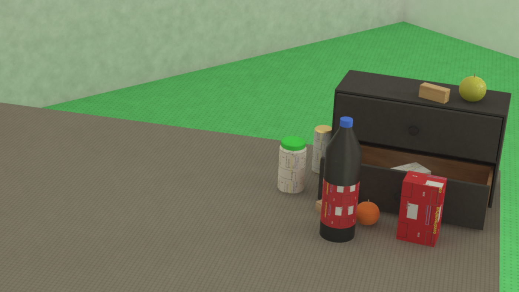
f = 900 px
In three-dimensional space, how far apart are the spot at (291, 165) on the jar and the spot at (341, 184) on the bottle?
0.9 feet
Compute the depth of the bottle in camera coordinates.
7 feet
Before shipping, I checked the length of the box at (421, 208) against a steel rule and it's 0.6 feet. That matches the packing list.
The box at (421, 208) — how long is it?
0.6 feet
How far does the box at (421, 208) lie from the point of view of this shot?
7.4 feet
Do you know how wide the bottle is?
0.3 feet
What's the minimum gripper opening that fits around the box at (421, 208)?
0.3 feet
